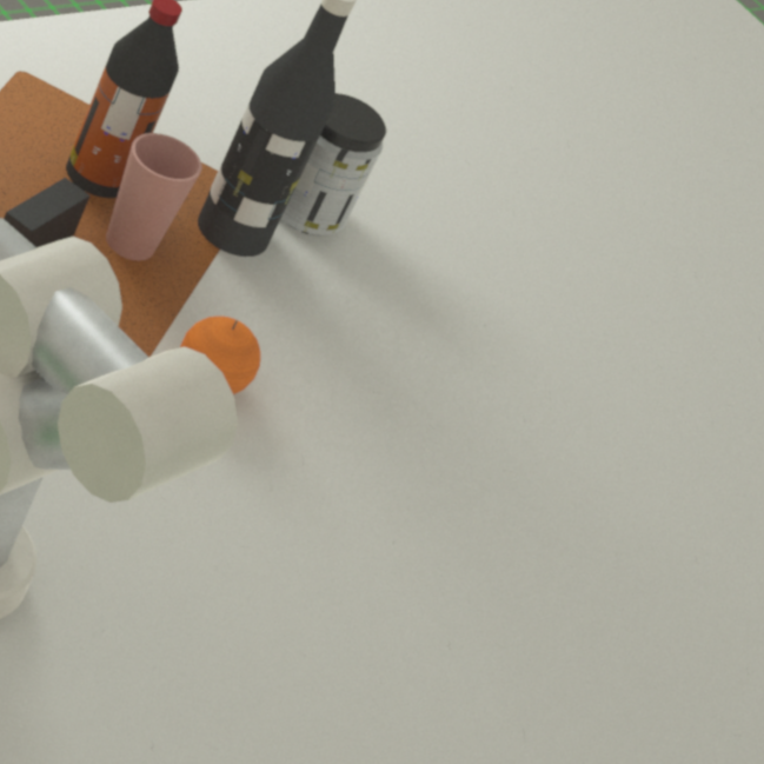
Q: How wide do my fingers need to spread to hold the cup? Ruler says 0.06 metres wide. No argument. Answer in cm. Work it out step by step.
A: Physical size ≈ 6.0 cm (from the question)
There's nothing to calculate: the width is 6.0 cm.
